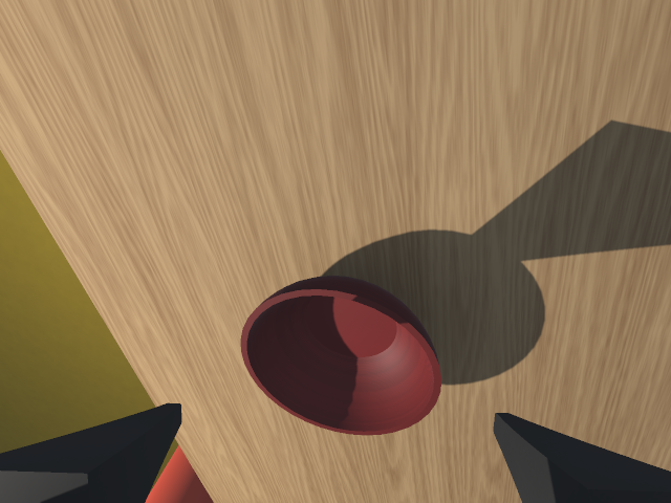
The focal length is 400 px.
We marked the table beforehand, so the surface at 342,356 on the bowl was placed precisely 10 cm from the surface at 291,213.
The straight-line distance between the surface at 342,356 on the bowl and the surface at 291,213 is 10 cm.
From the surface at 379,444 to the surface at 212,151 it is 24 cm.
